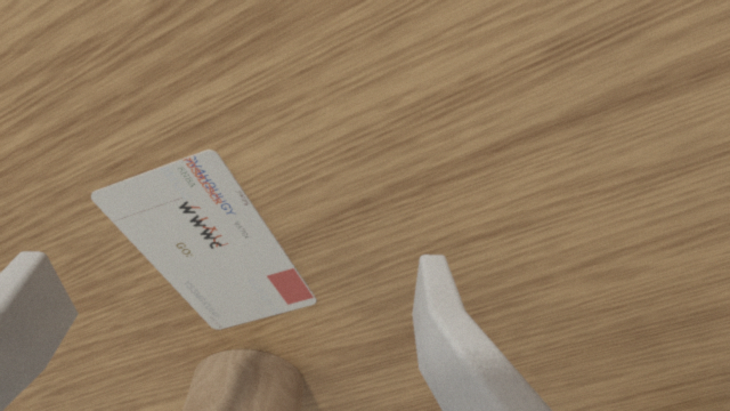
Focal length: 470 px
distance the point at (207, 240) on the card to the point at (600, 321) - 18.1 centimeters
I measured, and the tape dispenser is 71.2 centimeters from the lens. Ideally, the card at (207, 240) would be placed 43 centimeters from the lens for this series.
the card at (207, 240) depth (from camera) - 18.6 centimeters
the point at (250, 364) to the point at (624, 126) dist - 18.7 centimeters
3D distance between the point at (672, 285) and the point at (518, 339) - 7.1 centimeters
